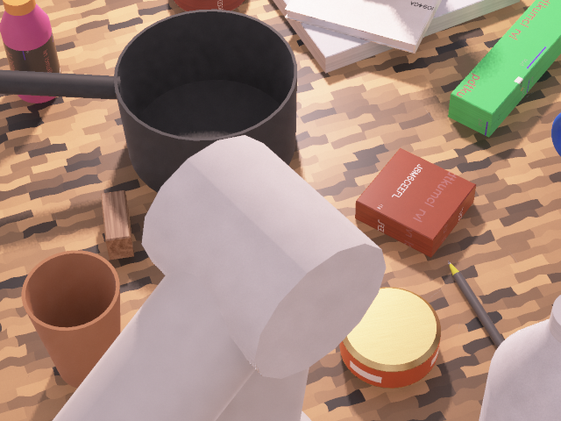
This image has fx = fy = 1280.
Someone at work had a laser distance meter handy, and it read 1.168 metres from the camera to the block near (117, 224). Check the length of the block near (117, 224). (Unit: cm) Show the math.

Depth ≈ 116.8 cm (your figure)
Endpoints: (113, 192), (120, 257)
Apparent size = √((120 − 113)² + (257 − 192)²) = 65 px
True size = depth × apparent size / focal length = 116.8 × 65 / 1280 = 5.9 cm
